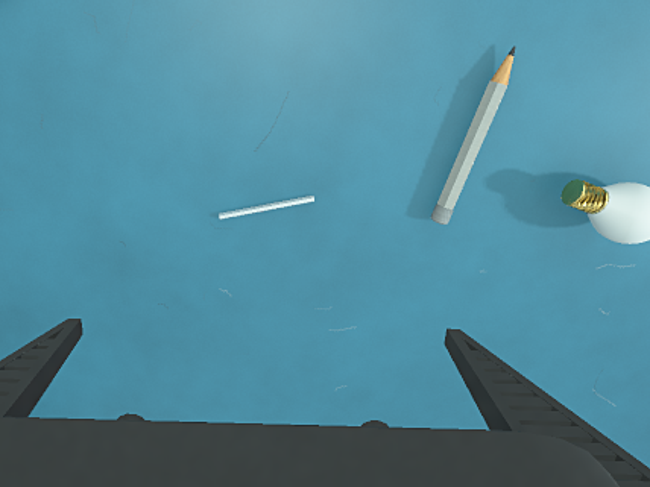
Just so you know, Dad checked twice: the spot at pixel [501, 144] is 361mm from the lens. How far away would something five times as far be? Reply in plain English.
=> It works out to 1805mm.
